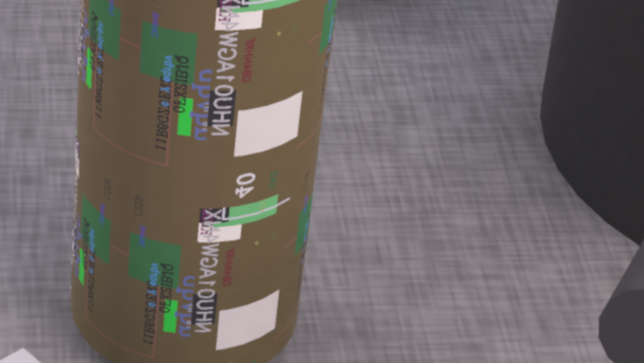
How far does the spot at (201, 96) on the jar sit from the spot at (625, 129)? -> 17.3 cm
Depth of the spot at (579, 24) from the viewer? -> Roughly 65.1 cm from the viewpoint.
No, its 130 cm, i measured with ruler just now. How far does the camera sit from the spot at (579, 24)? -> It's 130 cm.
